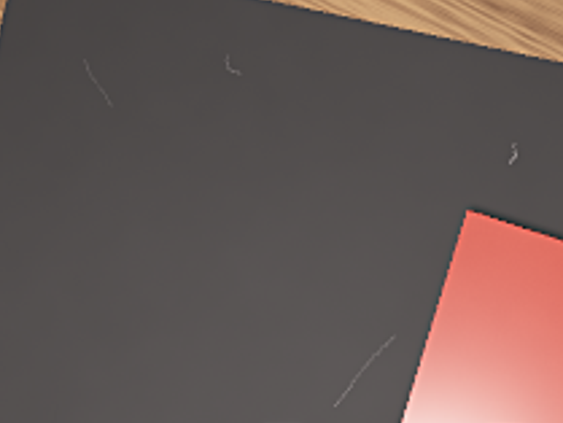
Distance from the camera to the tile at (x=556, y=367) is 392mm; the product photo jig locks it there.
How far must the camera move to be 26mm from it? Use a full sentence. Going by the figure you gave, it's 366mm.
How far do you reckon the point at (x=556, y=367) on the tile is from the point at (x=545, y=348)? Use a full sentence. The 3D distance between the point at (x=556, y=367) on the tile and the point at (x=545, y=348) comes to 8mm.
